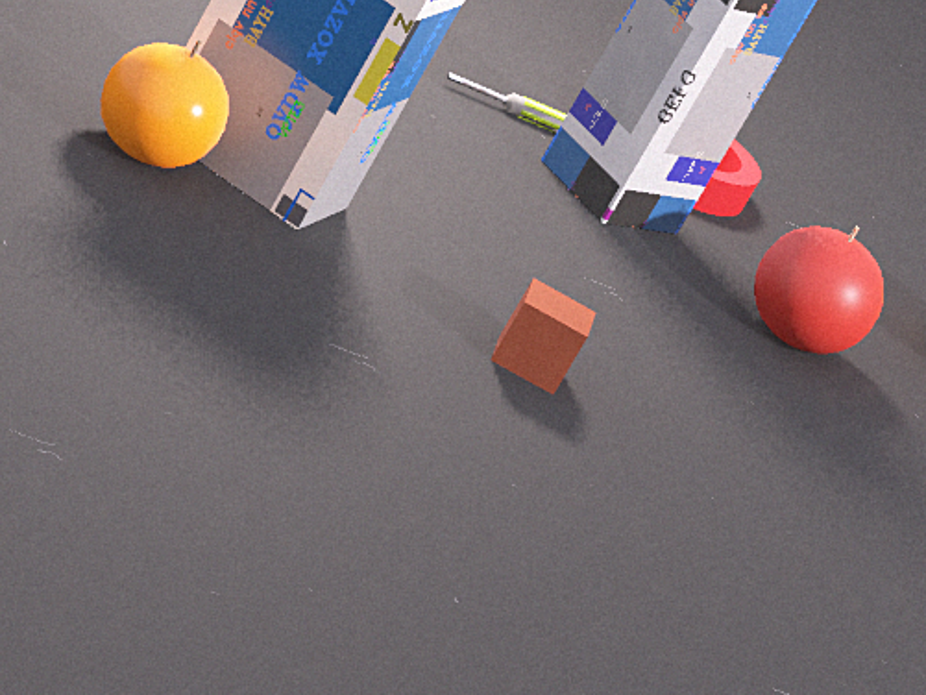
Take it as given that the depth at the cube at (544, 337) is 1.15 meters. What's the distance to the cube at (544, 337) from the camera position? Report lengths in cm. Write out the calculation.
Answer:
Distance = 115.0 cm (as stated)
So the depth is 115.0 cm.
